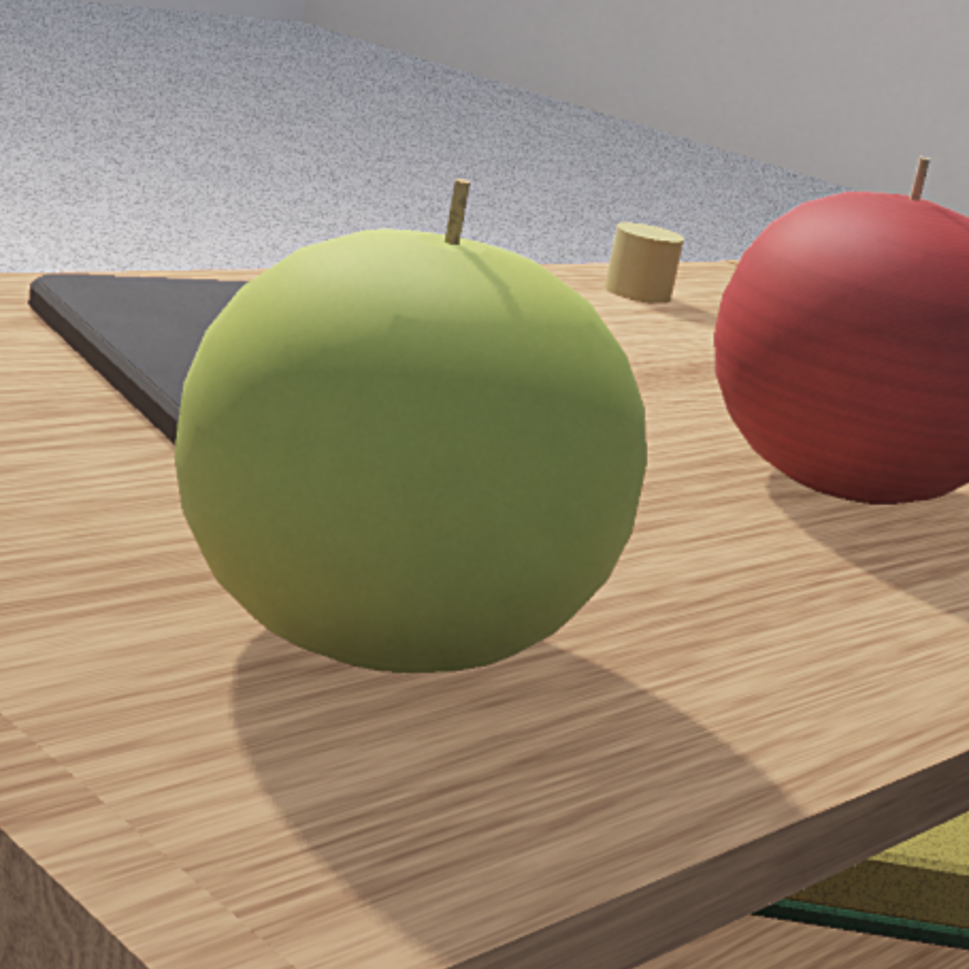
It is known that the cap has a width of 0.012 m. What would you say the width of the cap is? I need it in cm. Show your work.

Real size = 1.2 cm, as given
No estimate is needed, so the answer is 1.2 cm.
